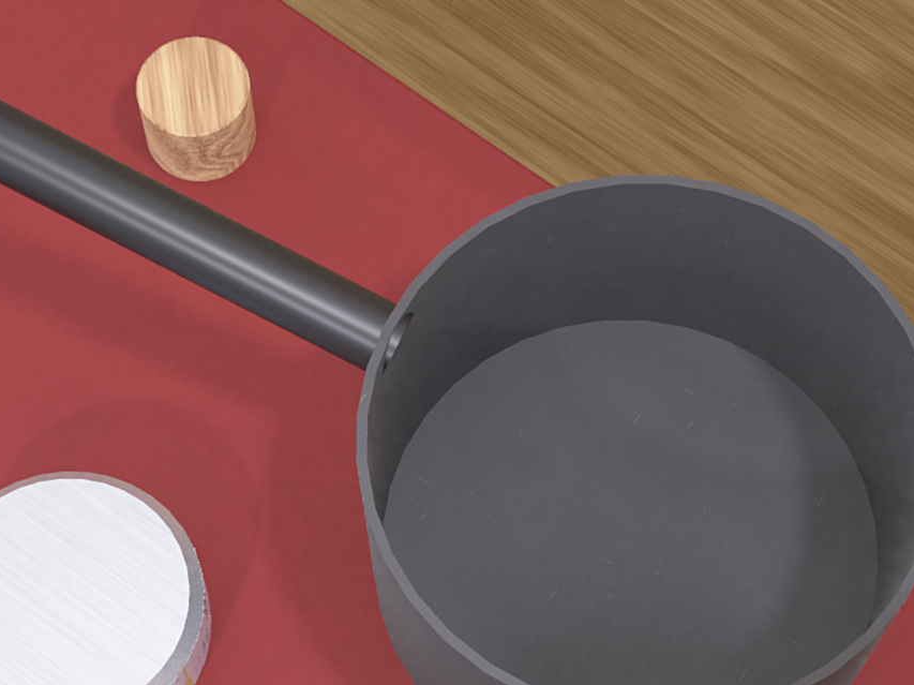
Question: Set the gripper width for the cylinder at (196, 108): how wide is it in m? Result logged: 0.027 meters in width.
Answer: No need to estimate: it's 0.027 meters.

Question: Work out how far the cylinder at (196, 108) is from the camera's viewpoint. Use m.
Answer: The depth is 0.613 meters.

